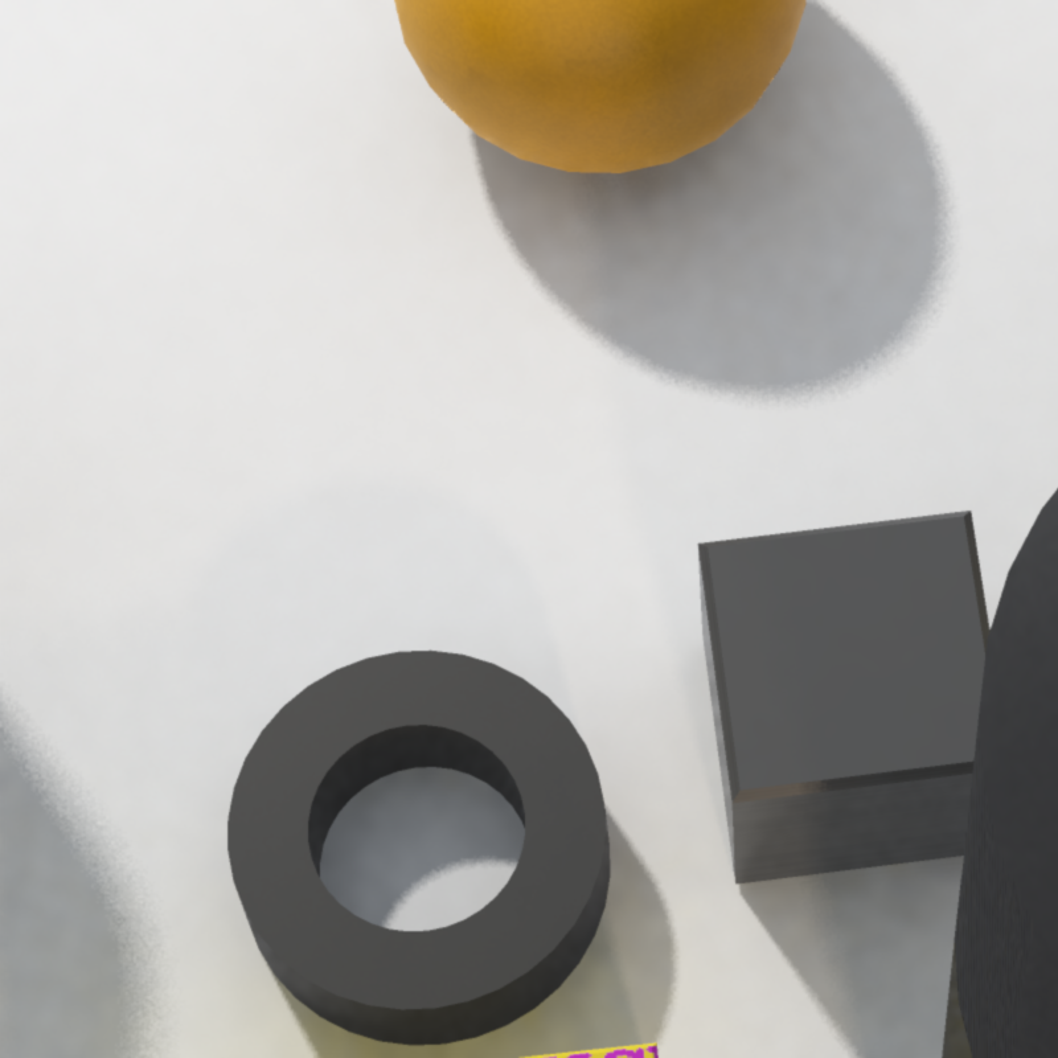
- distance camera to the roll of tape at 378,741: 0.695 m
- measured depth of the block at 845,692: 0.672 m
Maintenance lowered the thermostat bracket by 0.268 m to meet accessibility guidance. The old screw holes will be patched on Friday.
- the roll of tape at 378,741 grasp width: 0.055 m
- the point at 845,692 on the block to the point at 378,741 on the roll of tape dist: 0.074 m
